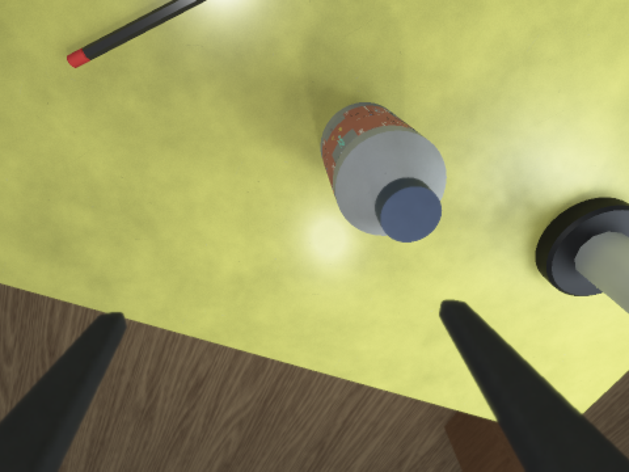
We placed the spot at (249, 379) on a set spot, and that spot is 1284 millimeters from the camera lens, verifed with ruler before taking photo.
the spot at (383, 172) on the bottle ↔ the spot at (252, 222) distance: 123 millimeters
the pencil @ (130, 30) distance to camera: 203 millimeters
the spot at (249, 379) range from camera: 1284 millimeters
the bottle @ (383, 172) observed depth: 166 millimeters
